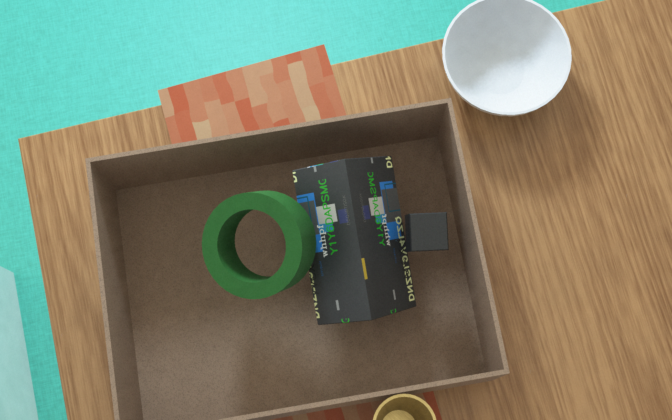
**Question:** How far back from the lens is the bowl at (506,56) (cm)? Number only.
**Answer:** 115.9

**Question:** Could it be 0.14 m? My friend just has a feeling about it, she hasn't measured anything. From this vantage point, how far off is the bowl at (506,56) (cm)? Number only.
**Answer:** 115.9

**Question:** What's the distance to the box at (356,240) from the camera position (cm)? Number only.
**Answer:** 97.2

